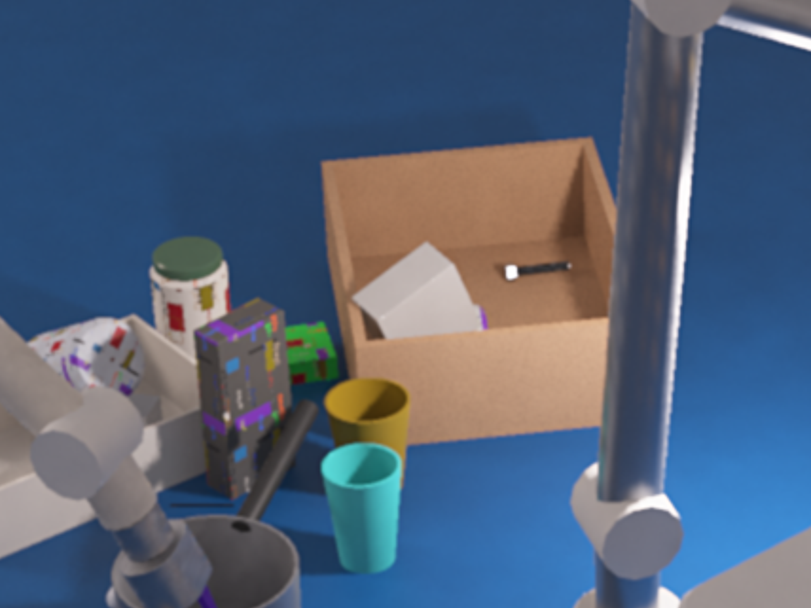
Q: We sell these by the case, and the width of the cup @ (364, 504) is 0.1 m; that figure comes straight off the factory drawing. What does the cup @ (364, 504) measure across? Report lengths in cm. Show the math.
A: Physical size: about 10.0 cm, as given
No estimate is needed, so the answer is 10.0 cm.
